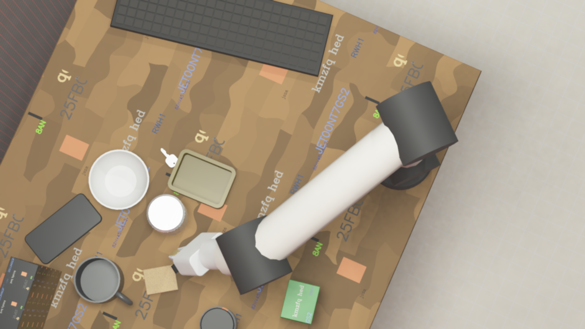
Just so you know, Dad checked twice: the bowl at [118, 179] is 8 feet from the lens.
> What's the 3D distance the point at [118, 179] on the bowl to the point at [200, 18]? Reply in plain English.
It comes to 1 foot.
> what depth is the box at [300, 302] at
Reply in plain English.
That's 7.6 feet.
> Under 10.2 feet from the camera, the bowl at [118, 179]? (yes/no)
Yes.
